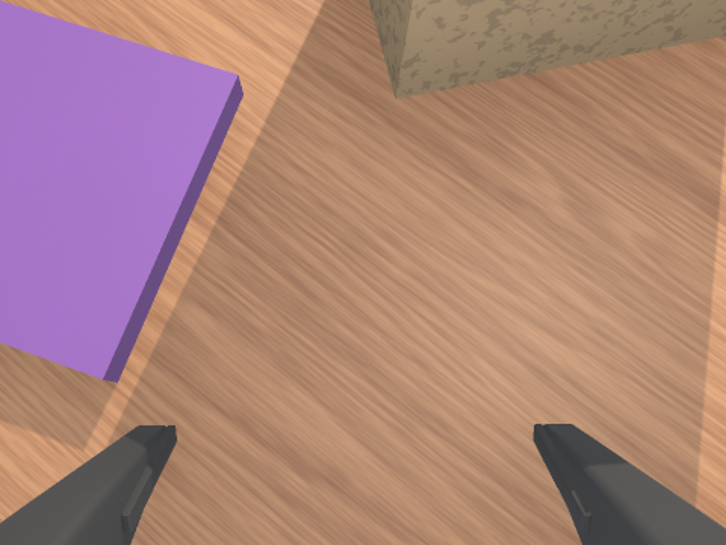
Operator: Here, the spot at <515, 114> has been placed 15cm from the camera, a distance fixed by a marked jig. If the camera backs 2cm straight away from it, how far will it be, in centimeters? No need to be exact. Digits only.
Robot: 17
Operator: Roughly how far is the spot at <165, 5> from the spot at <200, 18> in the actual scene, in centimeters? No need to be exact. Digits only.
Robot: 1
